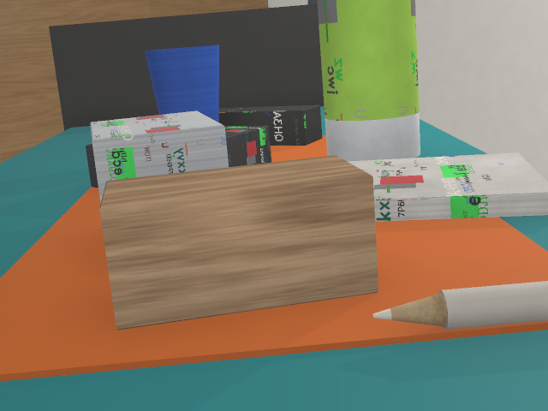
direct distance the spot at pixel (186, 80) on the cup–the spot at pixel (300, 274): 45.9 centimeters
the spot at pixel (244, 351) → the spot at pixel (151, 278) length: 5.7 centimeters
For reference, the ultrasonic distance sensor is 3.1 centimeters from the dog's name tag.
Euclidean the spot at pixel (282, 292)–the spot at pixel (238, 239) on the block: 3.3 centimeters
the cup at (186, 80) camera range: 74.3 centimeters
